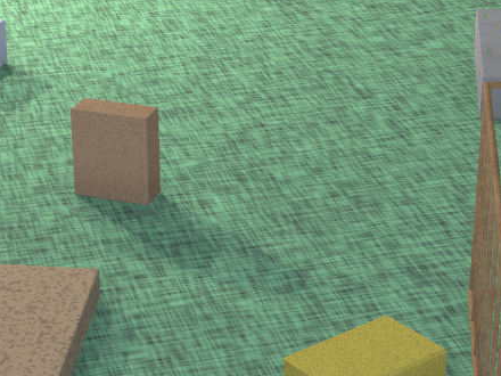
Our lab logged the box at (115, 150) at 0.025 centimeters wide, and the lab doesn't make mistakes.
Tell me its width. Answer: That 0.025 centimeters doesn't fit this picture. I'd estimate 7.2 centimeters.
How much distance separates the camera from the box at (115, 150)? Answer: 138.3 centimeters.
